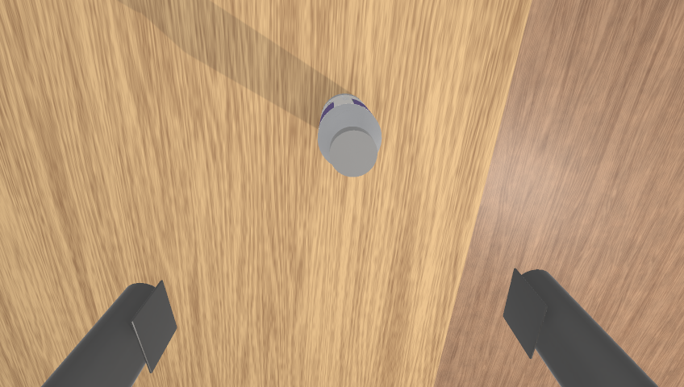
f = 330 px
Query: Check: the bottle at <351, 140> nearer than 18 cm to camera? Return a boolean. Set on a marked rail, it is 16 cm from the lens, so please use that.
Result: True.
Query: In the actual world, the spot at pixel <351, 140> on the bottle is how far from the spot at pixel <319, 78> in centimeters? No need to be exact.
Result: 12 cm.
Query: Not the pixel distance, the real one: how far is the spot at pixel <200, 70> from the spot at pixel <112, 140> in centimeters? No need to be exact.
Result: 10 cm.
